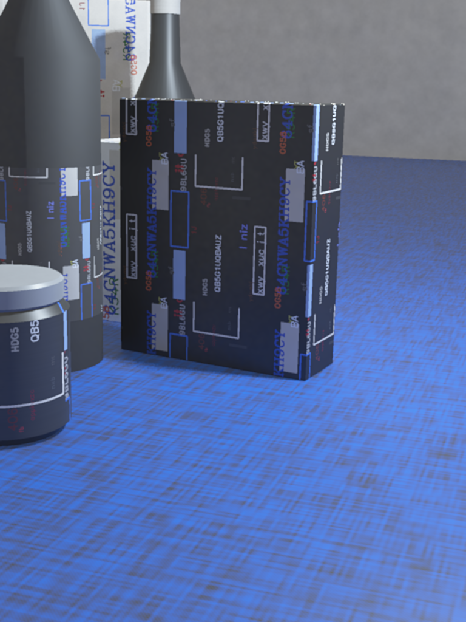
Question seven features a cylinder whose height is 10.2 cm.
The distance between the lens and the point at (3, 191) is 69.3 cm.
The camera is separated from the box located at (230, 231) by 72.2 cm.
